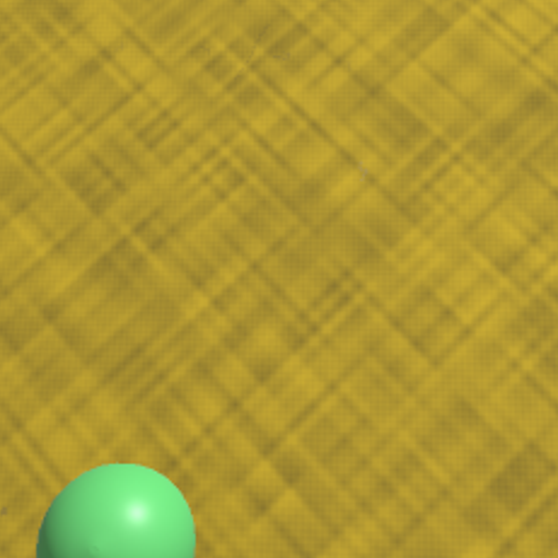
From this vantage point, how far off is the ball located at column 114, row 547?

18cm

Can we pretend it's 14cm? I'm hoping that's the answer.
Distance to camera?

18cm

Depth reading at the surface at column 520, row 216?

23cm

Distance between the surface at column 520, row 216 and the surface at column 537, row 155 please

2cm

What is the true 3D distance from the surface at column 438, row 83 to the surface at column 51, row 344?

13cm

